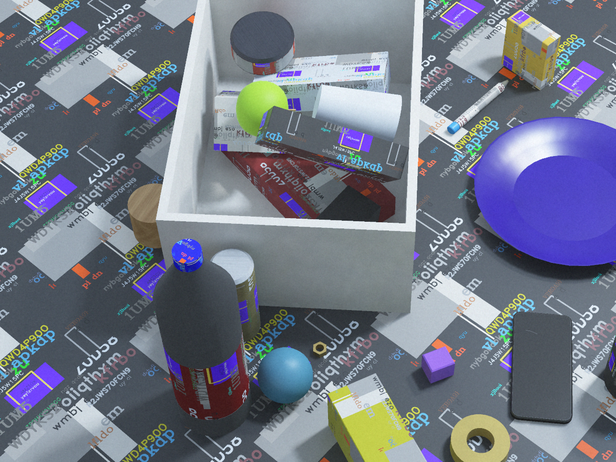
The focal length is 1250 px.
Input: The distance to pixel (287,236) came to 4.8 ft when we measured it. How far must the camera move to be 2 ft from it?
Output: Going by the figure you gave, it's 2.8 ft.
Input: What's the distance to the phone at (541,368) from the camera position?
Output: The depth is 5 ft.
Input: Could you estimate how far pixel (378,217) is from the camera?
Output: 5.3 ft from the camera.
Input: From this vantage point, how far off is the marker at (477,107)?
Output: 5.8 ft from the camera.
